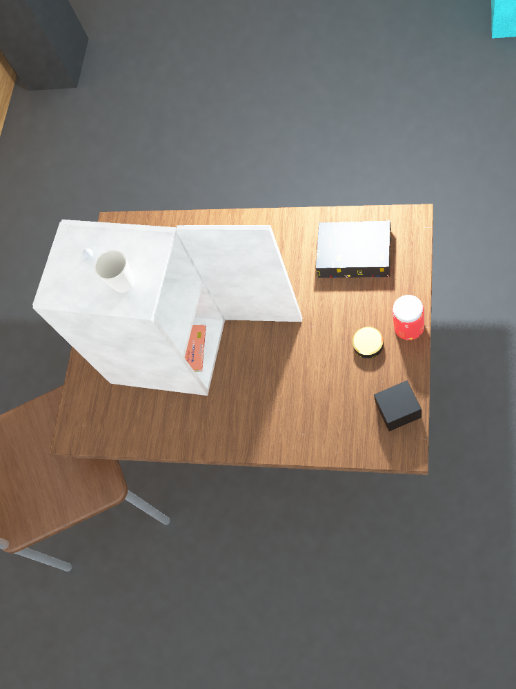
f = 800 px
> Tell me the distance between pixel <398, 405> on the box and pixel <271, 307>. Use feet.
about 1.5 ft
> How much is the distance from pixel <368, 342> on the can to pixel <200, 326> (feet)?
about 1.6 ft
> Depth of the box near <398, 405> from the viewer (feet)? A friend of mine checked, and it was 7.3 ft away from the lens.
7.3 ft
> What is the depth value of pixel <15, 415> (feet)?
about 8.9 ft
